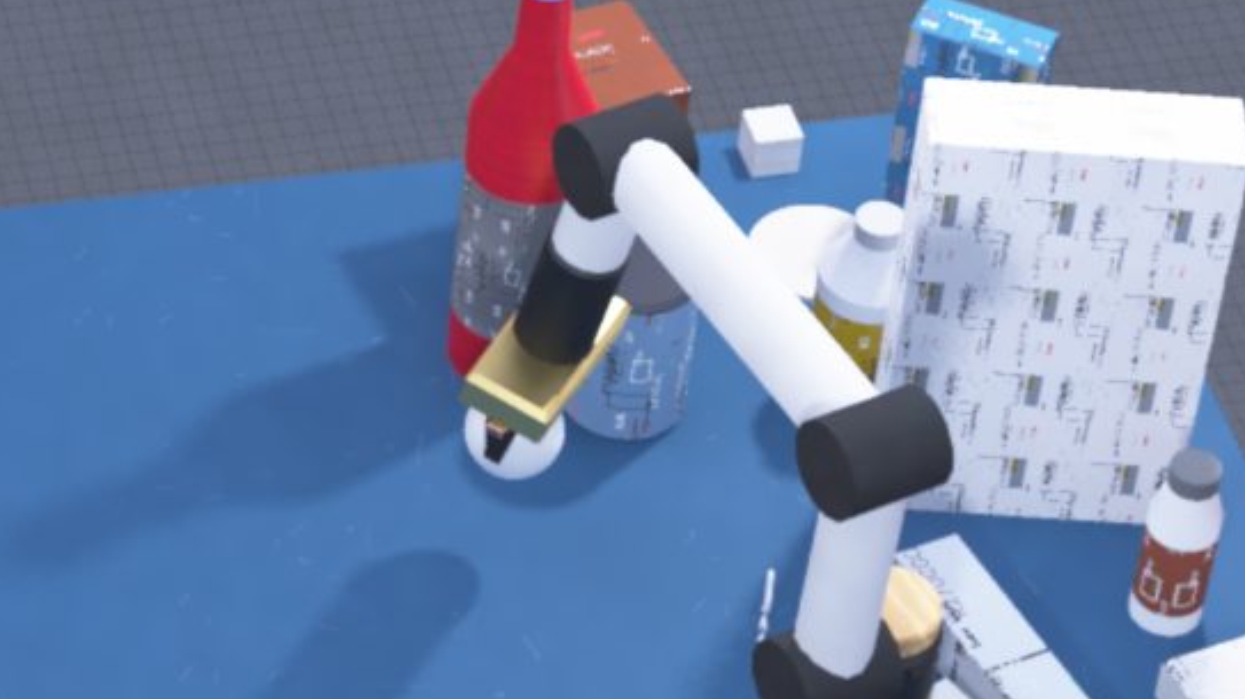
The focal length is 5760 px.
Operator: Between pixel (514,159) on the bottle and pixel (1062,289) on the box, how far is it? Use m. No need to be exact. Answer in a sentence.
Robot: My estimate is 0.3 meters.
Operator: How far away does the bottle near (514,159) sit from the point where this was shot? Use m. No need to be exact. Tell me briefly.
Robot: Estimated at 3.3 meters.
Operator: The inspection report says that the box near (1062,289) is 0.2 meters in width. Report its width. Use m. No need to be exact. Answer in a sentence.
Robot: No need to estimate: it's 0.2 meters.
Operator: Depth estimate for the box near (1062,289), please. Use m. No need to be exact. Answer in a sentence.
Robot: The depth is 3.5 meters.
